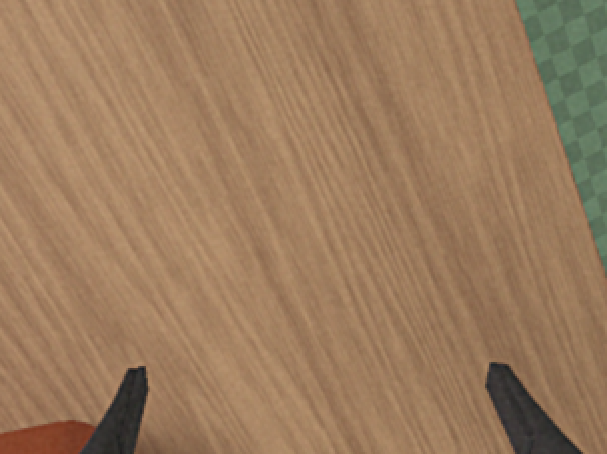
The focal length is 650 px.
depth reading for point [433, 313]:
11 inches
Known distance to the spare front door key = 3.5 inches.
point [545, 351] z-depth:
11 inches
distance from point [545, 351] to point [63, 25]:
9 inches
